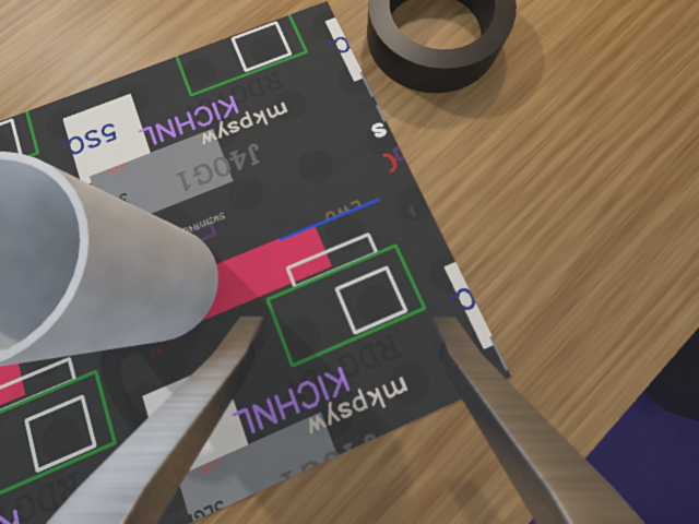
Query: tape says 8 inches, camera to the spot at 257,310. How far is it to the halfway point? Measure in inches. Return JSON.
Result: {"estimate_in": 4}
